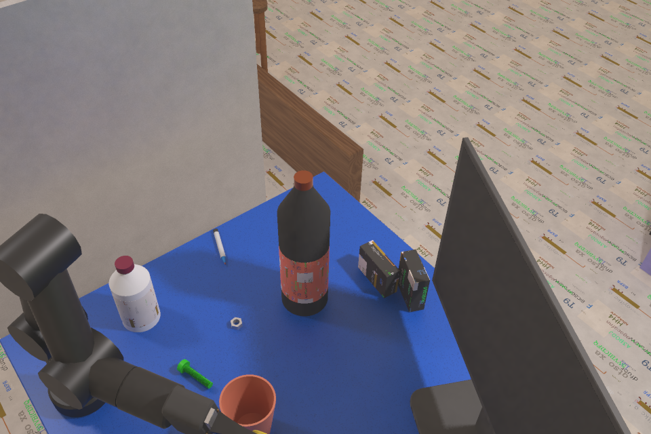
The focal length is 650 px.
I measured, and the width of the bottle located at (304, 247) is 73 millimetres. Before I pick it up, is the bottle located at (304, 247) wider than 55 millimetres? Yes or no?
yes
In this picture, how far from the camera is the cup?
about 919 millimetres
